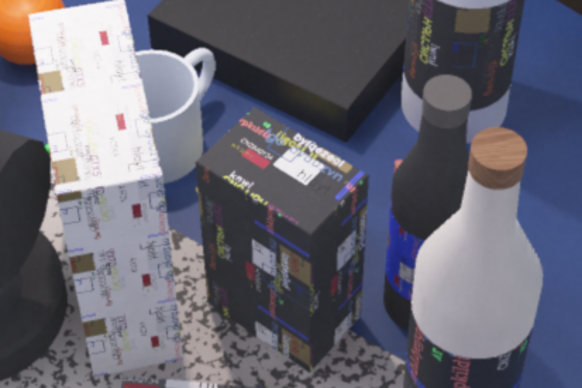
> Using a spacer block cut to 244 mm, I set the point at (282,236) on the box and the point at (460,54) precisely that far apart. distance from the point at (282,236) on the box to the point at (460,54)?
244 mm
